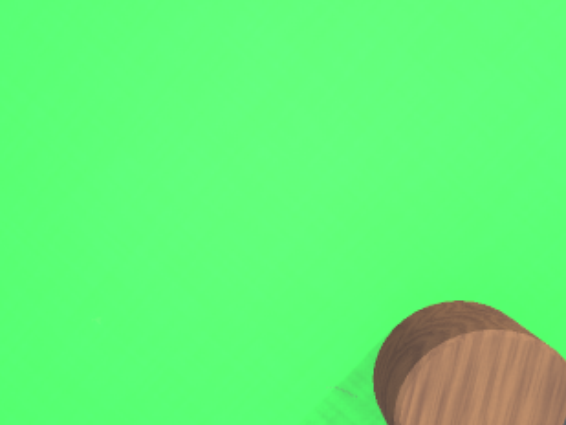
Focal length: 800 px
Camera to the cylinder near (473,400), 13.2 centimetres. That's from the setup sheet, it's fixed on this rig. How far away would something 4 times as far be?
52.8 centimetres.

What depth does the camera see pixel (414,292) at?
15.2 centimetres.

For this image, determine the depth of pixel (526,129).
14.9 centimetres.

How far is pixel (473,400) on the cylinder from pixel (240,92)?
6.5 centimetres.

